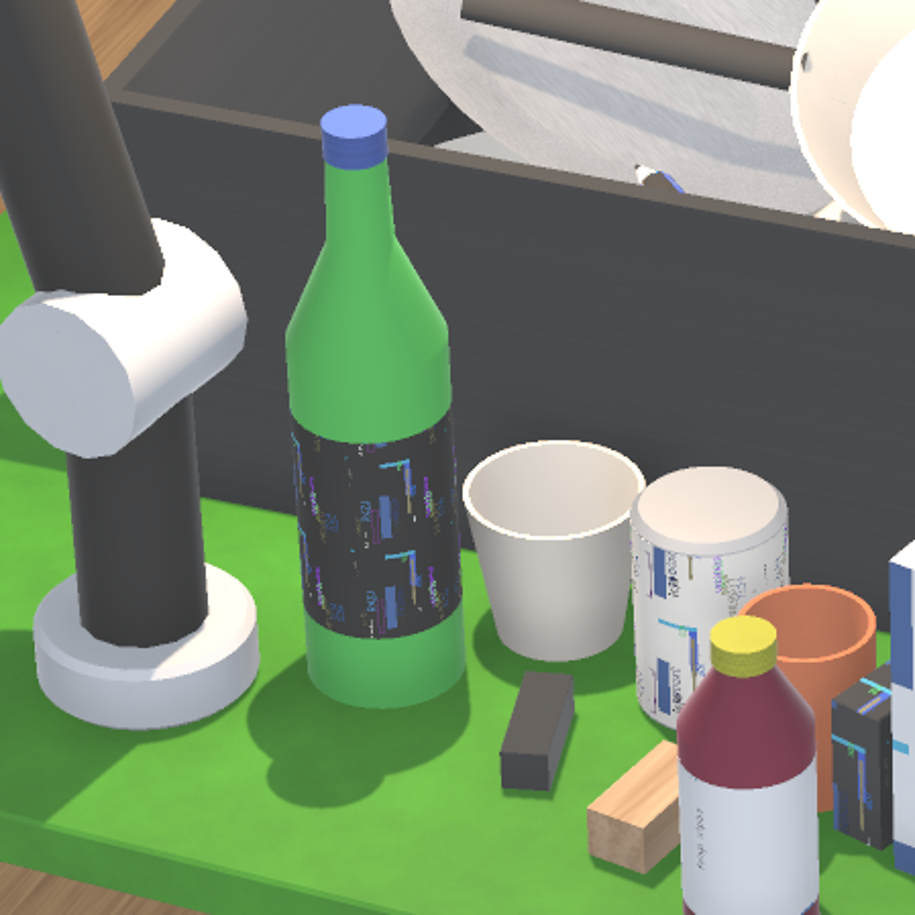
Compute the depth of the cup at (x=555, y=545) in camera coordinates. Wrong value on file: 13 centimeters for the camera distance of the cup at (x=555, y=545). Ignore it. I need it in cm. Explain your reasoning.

Real size ≈ 7.6 cm
Edge pixels: (474, 538), (631, 561)
Apparent size = √((631 - 474)² + (561 - 538)²) = 159 px
Focal length ≈ 7840 px
Distance from the camera = focal length × real size / apparent size = 7840 × 7.6 / 159 = 374.7 cm
